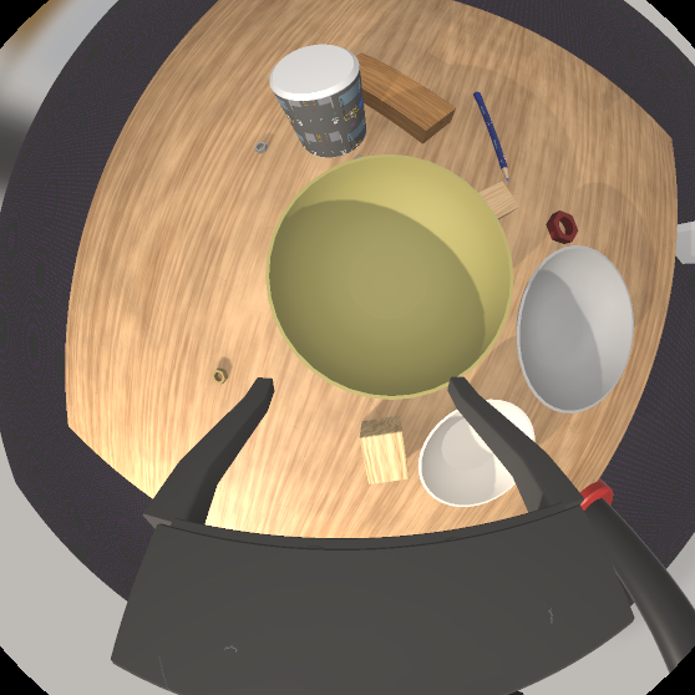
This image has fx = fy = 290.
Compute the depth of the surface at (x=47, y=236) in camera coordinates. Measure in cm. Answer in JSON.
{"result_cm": 111.1}
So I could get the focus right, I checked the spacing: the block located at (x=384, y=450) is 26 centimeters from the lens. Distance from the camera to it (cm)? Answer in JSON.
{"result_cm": 26}
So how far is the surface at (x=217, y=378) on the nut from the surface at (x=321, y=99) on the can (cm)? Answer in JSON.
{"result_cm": 30}
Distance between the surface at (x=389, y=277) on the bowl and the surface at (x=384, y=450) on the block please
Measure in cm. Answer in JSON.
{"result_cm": 16.8}
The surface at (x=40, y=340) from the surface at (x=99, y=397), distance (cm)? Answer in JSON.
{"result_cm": 210}
